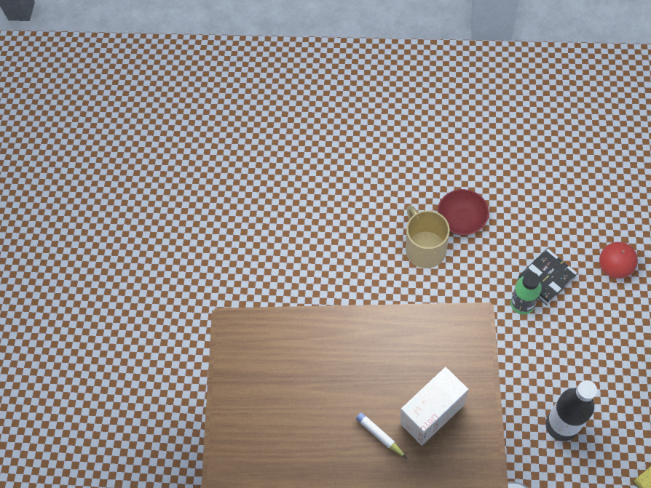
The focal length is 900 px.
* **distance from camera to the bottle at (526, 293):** 1.643 m
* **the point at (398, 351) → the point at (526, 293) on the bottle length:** 0.49 m
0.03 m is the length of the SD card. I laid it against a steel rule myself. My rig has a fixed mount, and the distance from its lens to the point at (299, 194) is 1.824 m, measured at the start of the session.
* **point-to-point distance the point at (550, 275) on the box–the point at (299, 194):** 0.523 m
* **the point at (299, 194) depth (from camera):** 1.824 m
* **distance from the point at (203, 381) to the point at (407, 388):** 0.591 m
